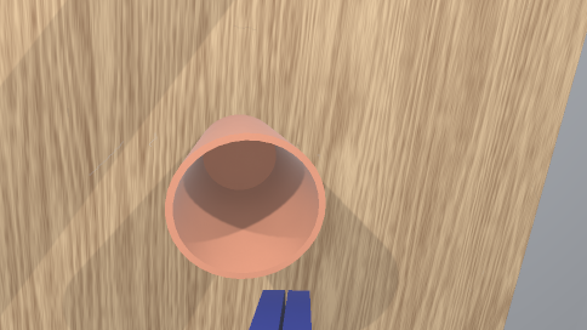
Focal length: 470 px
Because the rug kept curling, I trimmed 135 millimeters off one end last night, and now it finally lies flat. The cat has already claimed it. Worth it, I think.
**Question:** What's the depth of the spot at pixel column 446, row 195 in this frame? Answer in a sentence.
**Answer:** Its depth is about 301 millimeters.

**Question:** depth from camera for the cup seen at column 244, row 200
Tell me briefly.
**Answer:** 263 millimeters, roughly.

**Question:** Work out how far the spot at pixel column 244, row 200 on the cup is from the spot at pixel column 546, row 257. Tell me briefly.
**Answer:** Approximately 1172 millimeters.

